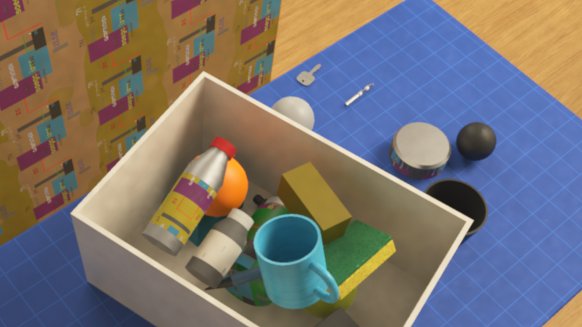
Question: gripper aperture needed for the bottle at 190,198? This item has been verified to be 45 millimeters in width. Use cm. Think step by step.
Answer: Real size = 4.5 cm (given)
Answer: 4.5 cm
